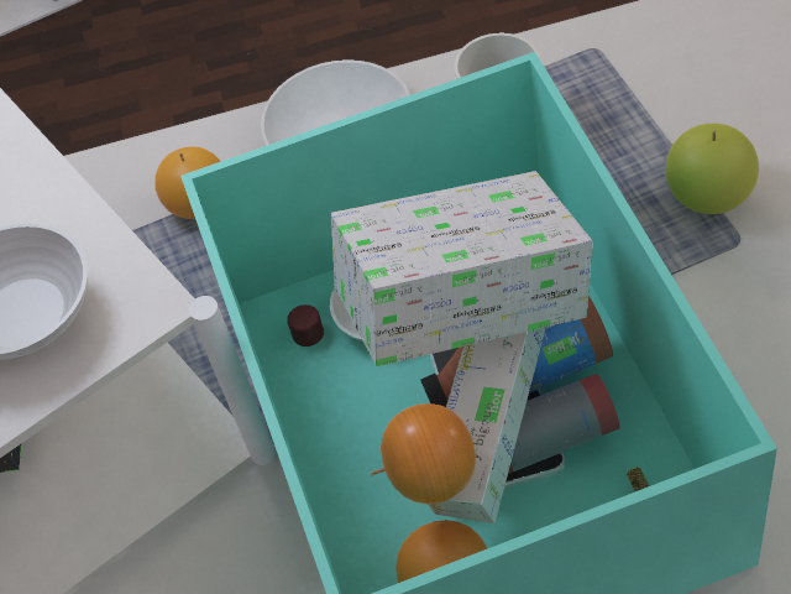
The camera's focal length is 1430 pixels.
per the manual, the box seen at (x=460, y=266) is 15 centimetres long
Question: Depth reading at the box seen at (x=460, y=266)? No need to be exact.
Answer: The camera is 78 centimetres from the box seen at (x=460, y=266).

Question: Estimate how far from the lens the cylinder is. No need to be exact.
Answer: That's 95 centimetres.

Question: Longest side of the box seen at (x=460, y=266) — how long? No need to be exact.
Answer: You said it's 15 centimetres.

